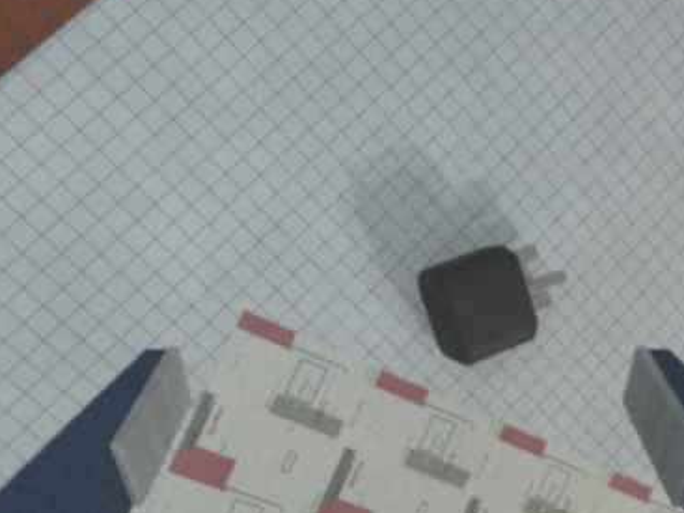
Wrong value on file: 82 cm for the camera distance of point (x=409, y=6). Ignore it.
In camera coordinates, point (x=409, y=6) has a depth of 24 cm.
